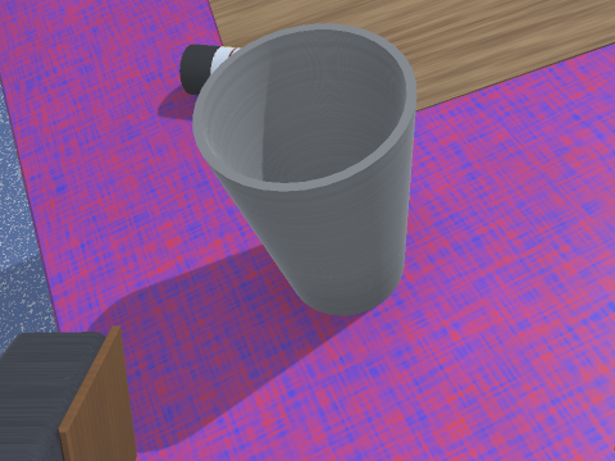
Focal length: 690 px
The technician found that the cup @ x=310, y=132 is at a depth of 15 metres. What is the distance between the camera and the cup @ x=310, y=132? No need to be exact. About 0.26 metres, going by the photo. Is 15 metres a typo?
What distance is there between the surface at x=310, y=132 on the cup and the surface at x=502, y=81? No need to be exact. 0.12 metres
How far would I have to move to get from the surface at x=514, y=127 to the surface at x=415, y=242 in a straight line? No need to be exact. 0.08 metres
